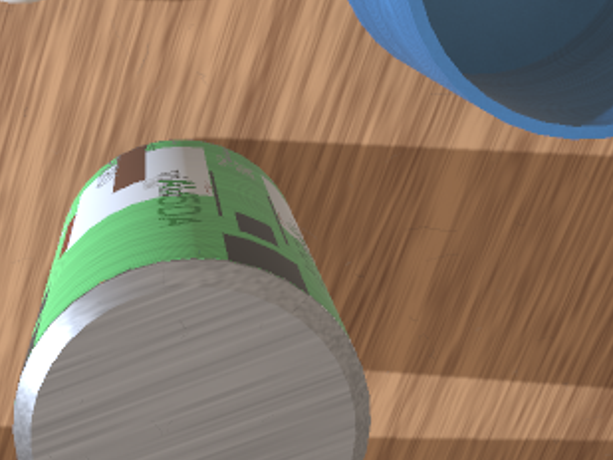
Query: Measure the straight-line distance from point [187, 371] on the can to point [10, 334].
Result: Straight-line distance, point [187, 371] on the can to point [10, 334]: 12.9 cm.
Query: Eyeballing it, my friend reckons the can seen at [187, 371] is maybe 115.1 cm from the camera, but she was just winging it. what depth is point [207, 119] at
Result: Point [207, 119] is at a depth of 28.1 cm.
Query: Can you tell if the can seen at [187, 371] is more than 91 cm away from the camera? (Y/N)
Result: N
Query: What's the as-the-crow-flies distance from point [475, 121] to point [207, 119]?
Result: The 3D distance between point [475, 121] and point [207, 119] comes to 8.3 cm.
